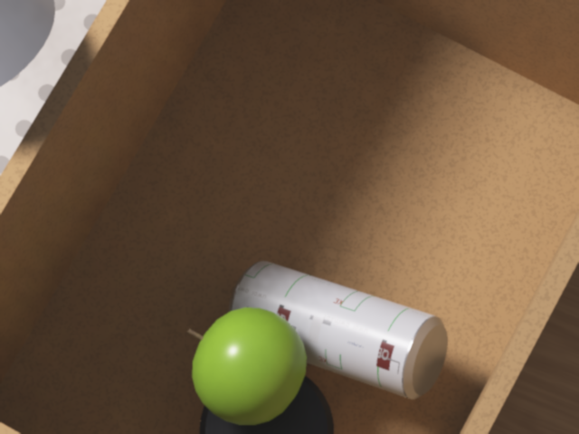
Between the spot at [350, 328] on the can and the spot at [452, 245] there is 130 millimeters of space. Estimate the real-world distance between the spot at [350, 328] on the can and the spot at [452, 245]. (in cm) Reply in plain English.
The vector from the spot at [350, 328] on the can to the spot at [452, 245] has a length of 13 cm.
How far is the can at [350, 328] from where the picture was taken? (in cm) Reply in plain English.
The range from the camera to the can at [350, 328] is 116.2 cm.
